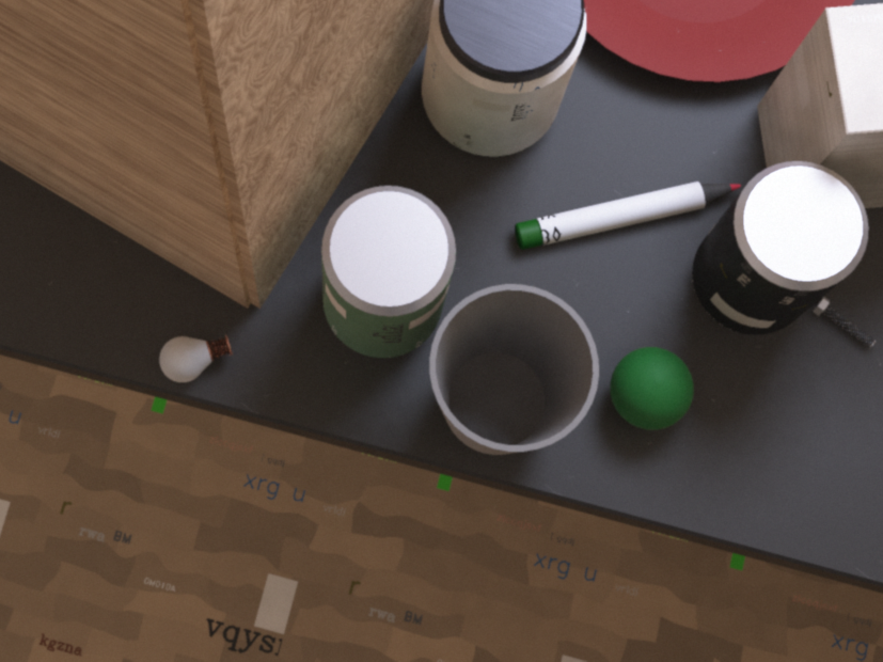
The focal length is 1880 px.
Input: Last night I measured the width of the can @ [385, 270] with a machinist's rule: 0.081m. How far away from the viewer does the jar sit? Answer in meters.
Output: 1.197m
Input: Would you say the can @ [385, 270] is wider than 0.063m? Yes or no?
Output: Yes
